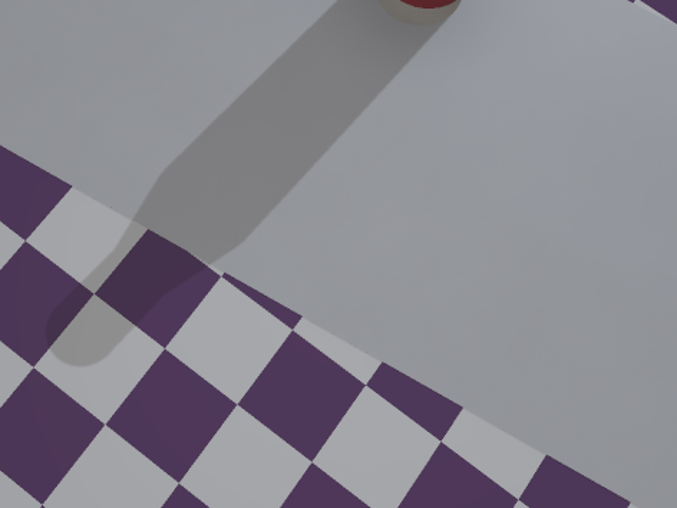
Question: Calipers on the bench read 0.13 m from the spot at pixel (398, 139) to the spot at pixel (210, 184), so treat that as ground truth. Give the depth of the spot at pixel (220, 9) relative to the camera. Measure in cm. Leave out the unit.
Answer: 42

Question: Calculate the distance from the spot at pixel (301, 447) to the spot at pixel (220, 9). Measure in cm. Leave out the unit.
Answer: 30

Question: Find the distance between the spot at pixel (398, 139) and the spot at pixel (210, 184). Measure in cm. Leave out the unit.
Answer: 13

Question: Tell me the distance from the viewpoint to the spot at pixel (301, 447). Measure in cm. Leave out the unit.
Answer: 36.7

